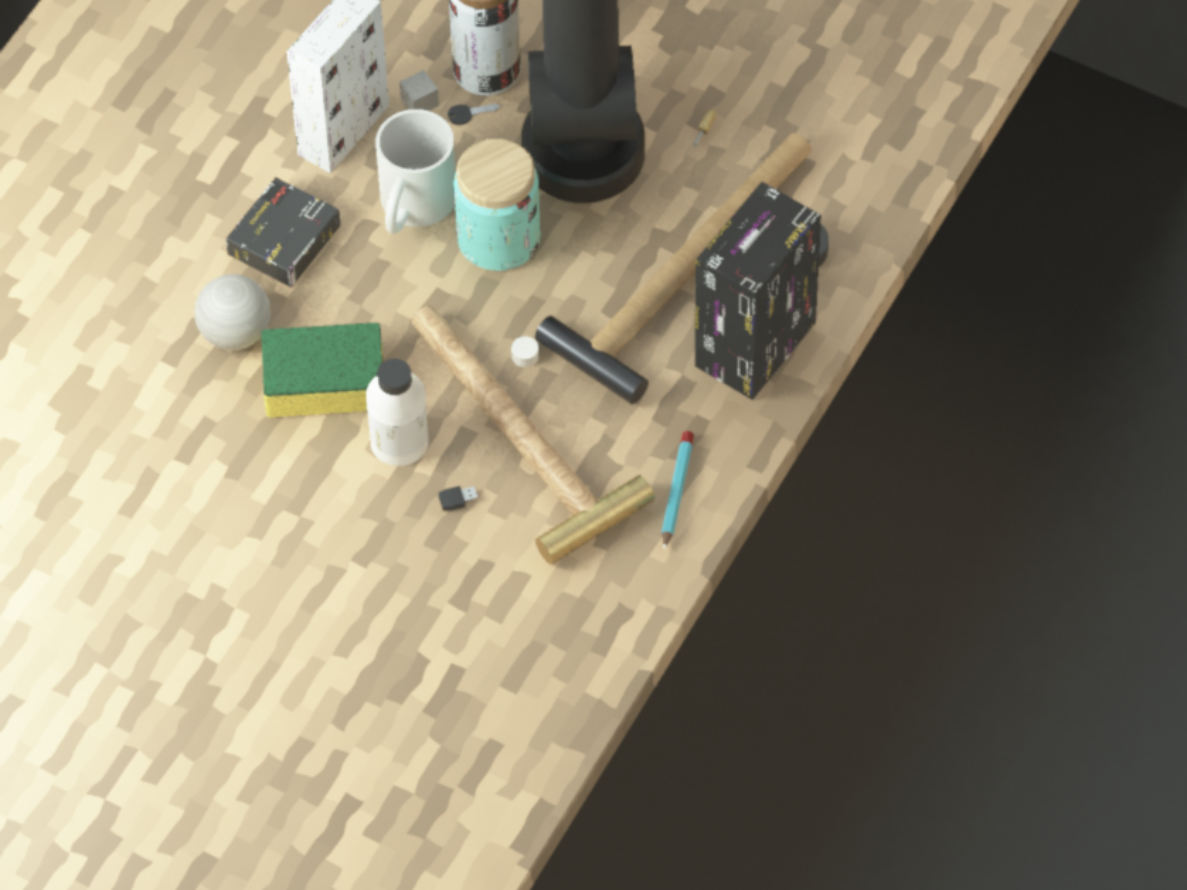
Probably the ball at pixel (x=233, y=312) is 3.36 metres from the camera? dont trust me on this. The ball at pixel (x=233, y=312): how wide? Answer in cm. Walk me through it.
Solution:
Depth ≈ 426.0 cm
Endpoints: (199, 295), (264, 328)
Apparent size = √((264 - 199)² + (328 - 295)²) = 73 px
Focal length ≈ 4790 px
True size = depth · apparent size / focal length = 426.0 · 73 / 4790 = 6.5 cm
